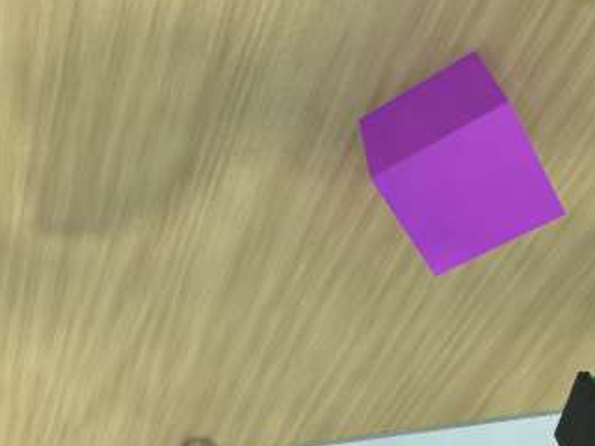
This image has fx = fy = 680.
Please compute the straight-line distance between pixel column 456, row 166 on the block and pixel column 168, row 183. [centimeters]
6.3
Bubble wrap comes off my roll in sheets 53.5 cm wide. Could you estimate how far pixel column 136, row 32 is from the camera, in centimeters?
13.1
